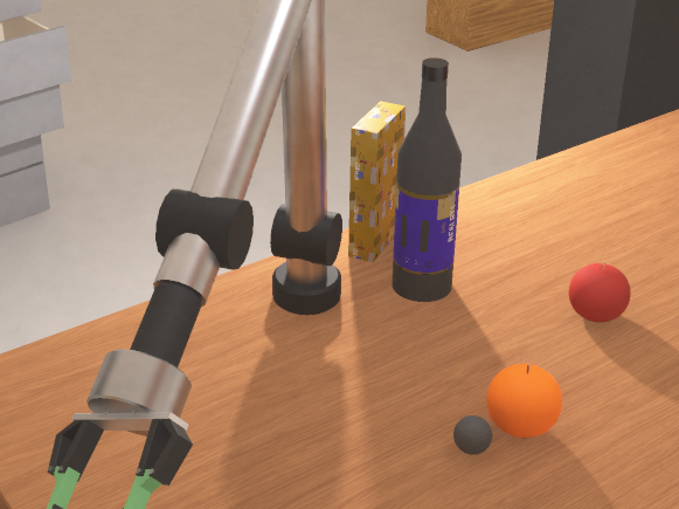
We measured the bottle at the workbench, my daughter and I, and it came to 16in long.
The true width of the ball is 2in.
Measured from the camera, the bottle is 70.6in away.
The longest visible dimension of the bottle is 16in.
